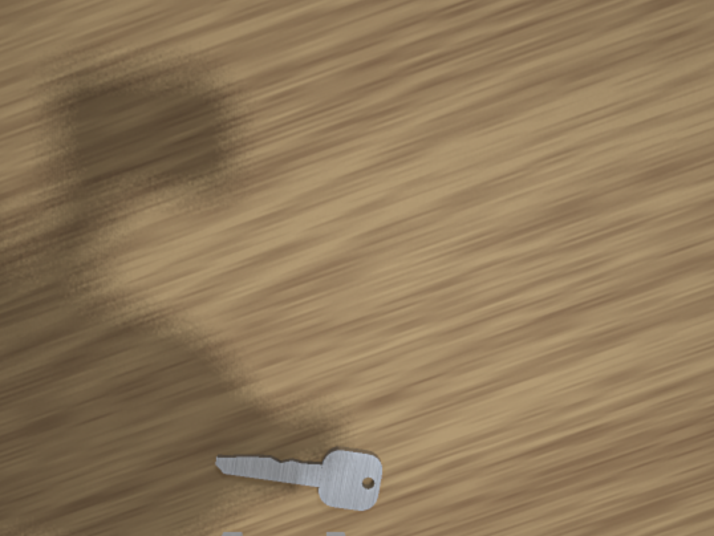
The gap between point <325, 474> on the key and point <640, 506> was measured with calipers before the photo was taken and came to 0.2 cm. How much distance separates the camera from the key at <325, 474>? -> 18.6 cm
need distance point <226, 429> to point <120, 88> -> 10.7 cm
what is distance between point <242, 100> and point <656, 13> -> 12.3 cm
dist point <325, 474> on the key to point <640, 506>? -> 0.2 cm can't be right. It looks like about 10.3 cm.
